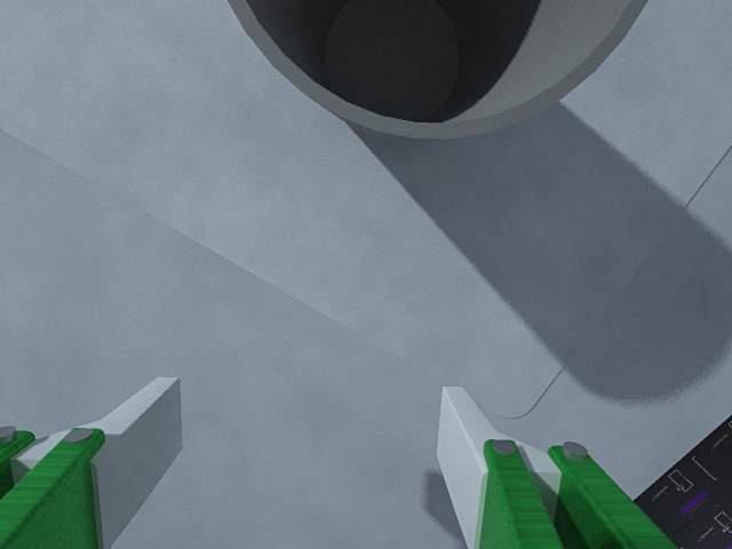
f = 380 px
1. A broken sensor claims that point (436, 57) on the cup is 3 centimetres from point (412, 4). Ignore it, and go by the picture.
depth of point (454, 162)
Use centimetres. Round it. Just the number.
17
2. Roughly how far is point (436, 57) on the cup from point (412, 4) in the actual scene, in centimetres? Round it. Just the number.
2
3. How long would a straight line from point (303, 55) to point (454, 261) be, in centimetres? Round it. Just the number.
11
